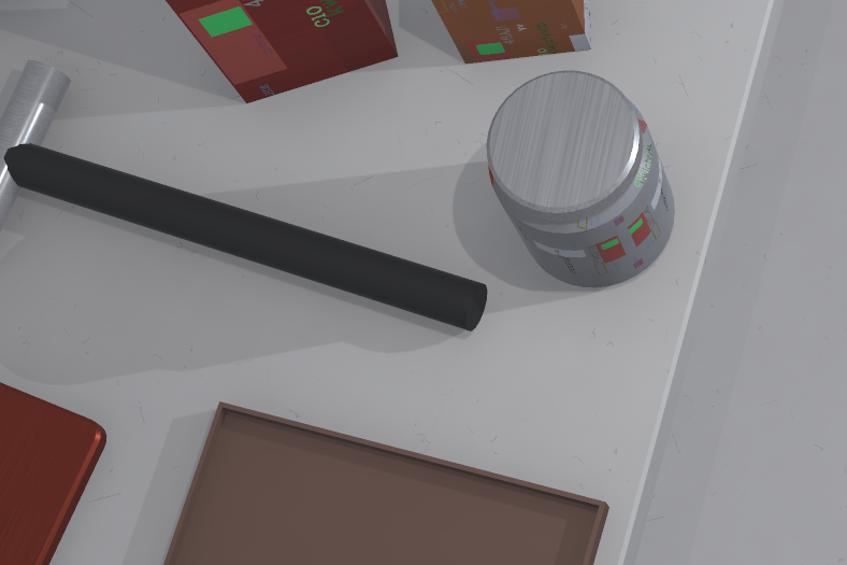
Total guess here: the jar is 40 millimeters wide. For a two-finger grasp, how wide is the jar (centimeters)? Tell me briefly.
My estimate is 7.4cm.
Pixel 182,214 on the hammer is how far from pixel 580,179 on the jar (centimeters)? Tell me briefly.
I get 23.8cm.
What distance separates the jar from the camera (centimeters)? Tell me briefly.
Close to 94.4cm.
